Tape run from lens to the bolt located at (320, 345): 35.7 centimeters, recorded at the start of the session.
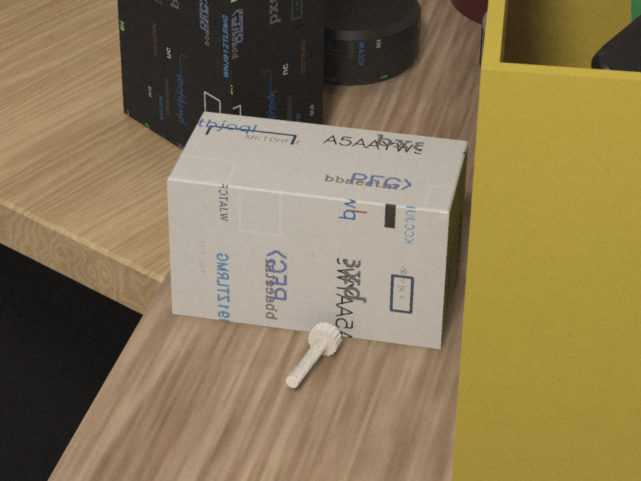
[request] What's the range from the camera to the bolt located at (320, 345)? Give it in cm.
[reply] That's given as 35.7 centimeters.
